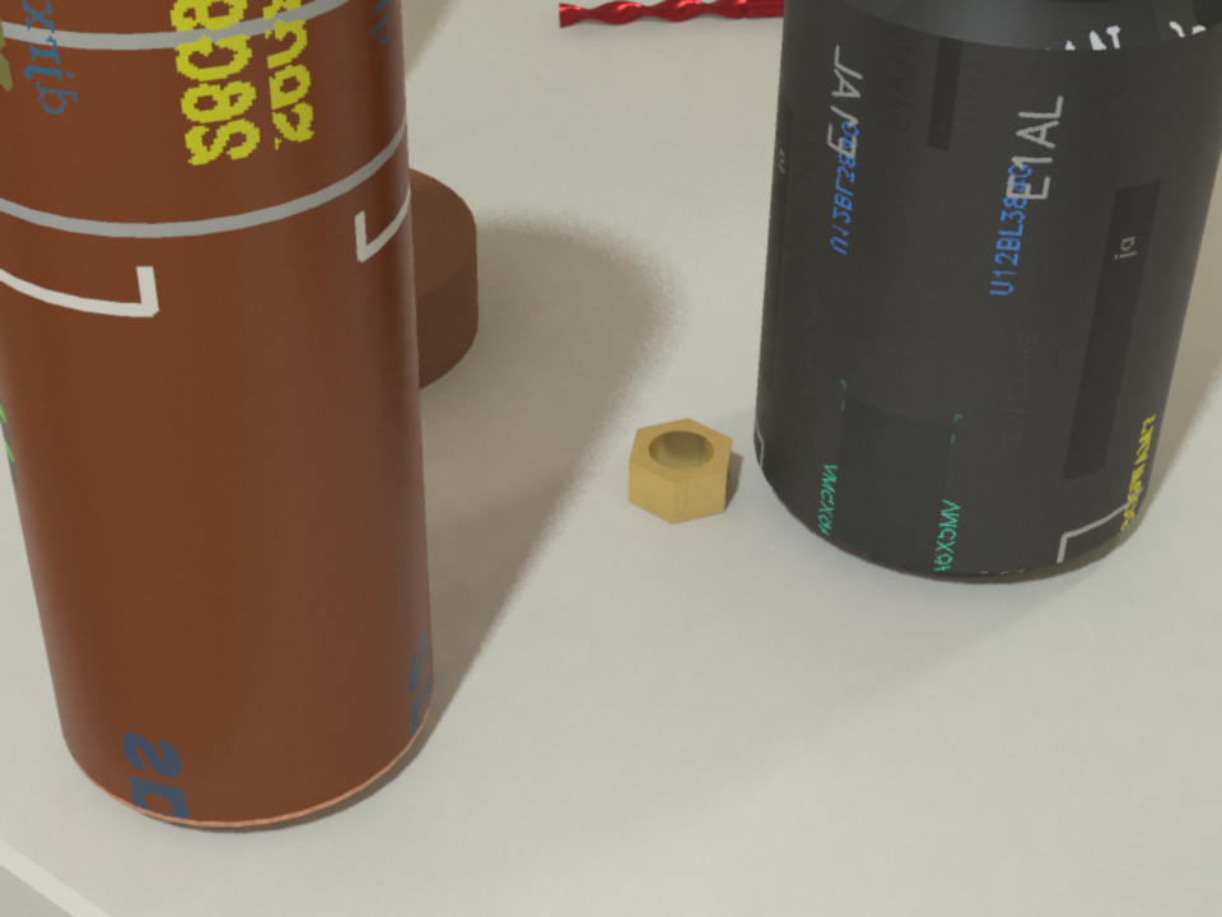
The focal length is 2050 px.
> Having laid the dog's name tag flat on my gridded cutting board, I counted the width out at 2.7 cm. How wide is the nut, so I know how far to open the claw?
1.6 cm
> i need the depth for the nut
33.3 cm
